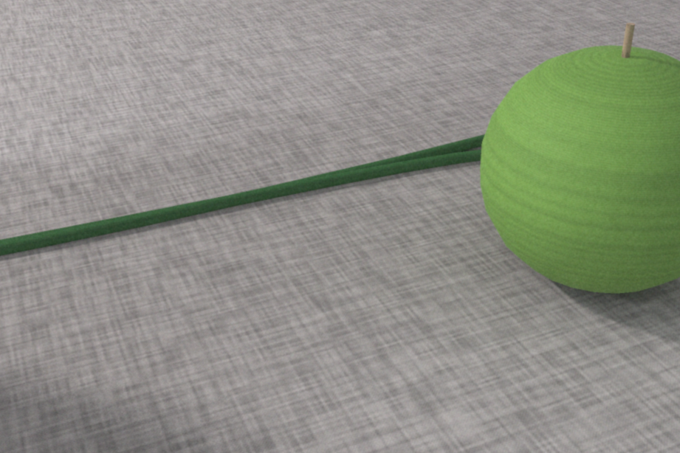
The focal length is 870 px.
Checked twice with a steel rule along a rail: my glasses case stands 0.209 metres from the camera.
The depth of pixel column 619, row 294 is 0.288 metres.
